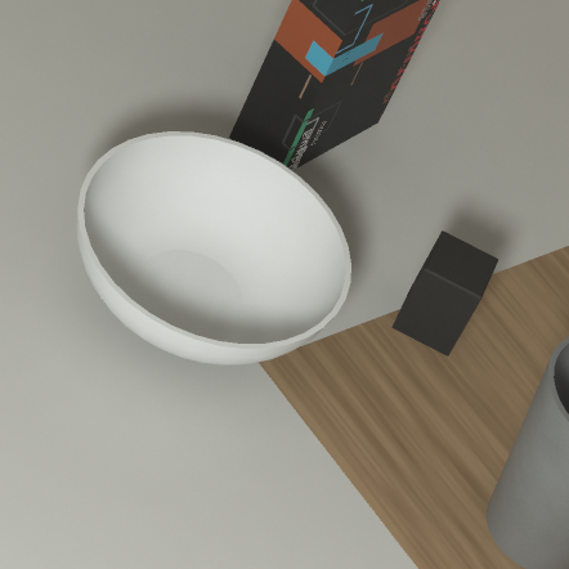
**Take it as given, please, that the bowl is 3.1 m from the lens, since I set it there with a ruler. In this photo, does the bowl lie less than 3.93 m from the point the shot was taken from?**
Yes.

